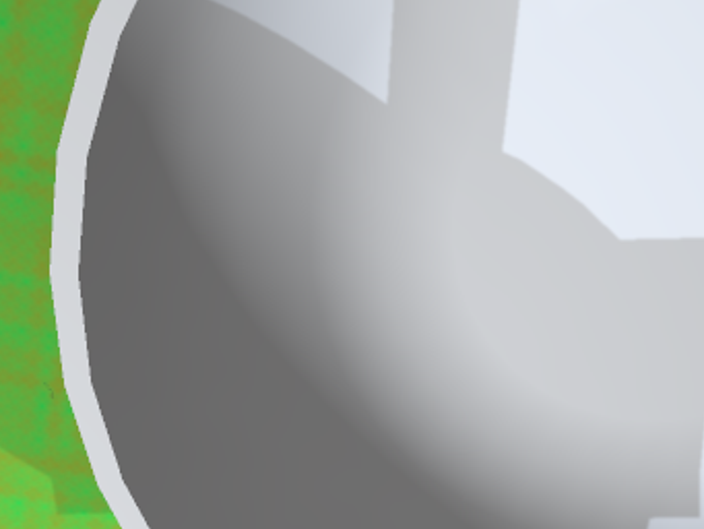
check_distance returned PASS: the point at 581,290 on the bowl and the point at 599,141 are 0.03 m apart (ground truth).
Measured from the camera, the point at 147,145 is 0.17 m away.
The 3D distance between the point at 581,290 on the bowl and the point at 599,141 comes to 0.03 m.
